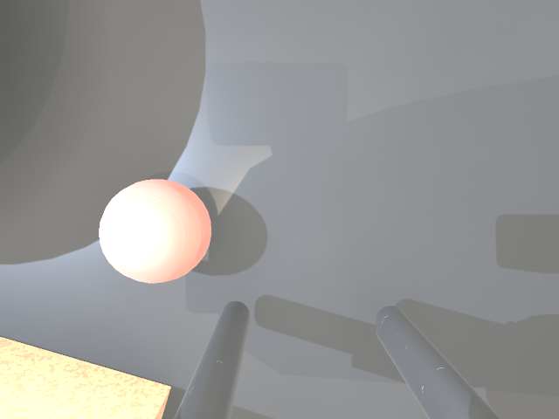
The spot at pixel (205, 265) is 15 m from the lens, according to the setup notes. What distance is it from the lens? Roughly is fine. Roughly 15 cm. The 15 m figure must have the wrong number or unit.
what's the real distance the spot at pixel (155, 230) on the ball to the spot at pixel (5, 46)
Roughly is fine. I get 12 cm.
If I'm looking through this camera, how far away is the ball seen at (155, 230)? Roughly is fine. Estimated at 10 cm.
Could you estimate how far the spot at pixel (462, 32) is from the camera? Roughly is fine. Maybe 14 cm.
